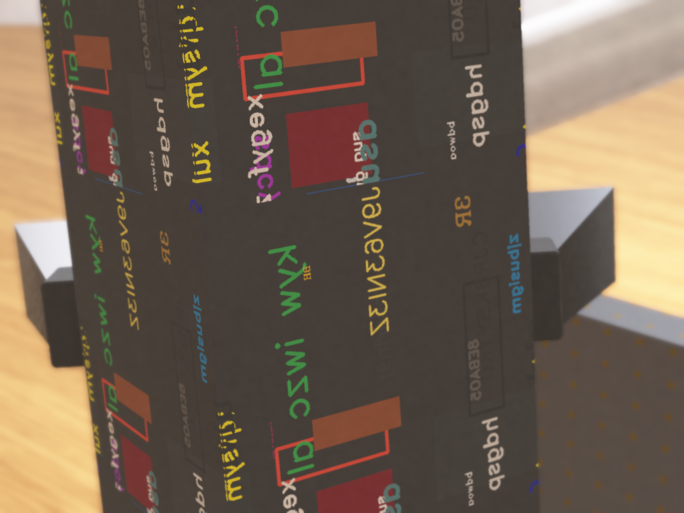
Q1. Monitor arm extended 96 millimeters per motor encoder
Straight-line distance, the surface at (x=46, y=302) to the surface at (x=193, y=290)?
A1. Around 76 millimeters

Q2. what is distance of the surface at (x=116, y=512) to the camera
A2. Around 279 millimeters

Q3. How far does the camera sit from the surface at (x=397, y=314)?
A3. Around 235 millimeters

